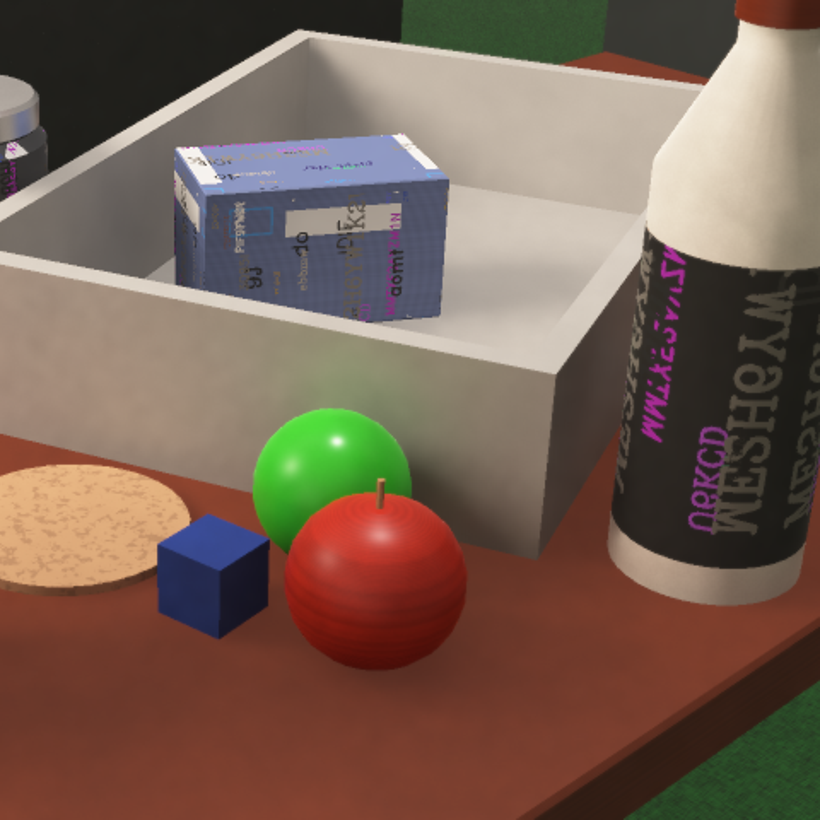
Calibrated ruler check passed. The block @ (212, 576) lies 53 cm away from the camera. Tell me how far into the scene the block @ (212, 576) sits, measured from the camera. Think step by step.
Depth ~ 53.0 cm (from the question)
So the depth is 53.0 cm.
